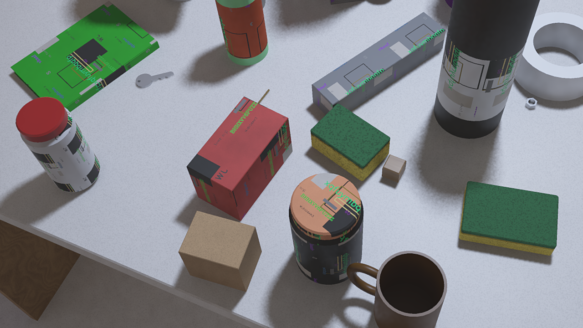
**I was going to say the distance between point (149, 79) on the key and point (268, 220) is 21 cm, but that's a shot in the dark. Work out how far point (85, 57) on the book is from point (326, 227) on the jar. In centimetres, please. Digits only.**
50.1

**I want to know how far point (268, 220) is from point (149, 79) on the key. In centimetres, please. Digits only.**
28.9

